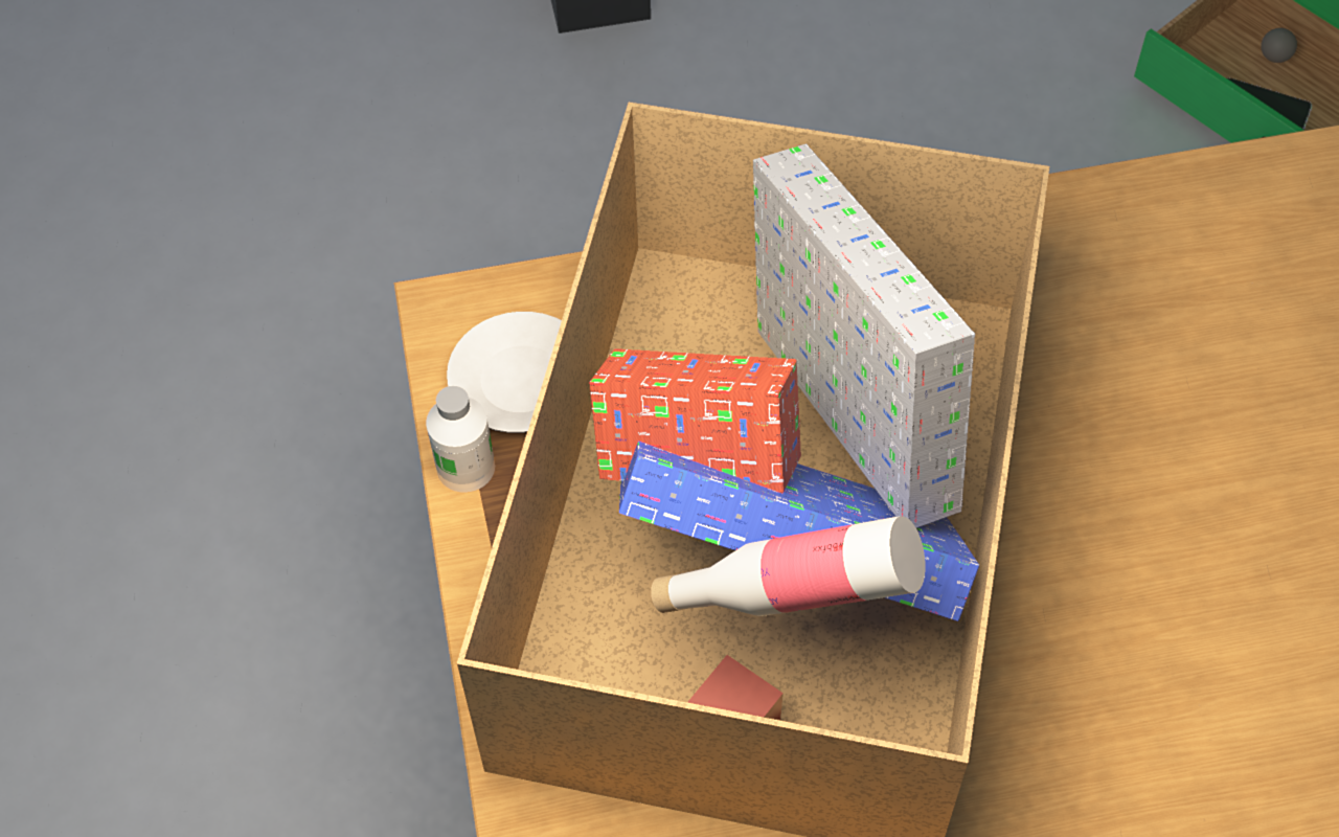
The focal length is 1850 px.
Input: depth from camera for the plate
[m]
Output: Close to 1.86 meters.
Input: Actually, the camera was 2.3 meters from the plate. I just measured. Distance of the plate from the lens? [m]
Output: You said it's 2.3 meters.
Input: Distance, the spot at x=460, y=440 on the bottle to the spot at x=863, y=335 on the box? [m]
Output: It comes to 0.51 meters.
